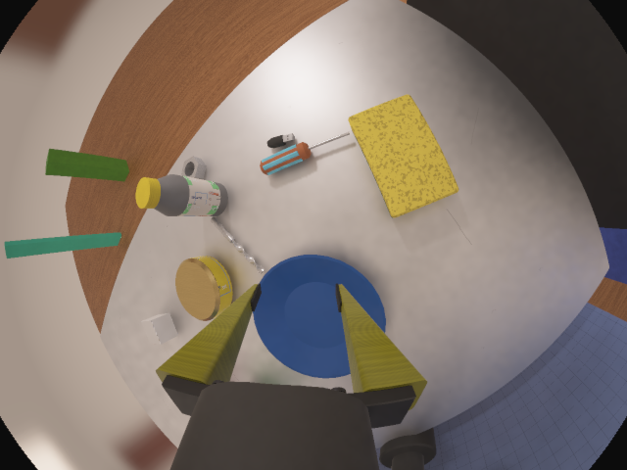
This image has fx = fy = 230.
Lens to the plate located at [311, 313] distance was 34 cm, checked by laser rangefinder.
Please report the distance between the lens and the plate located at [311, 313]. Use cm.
34 centimeters.

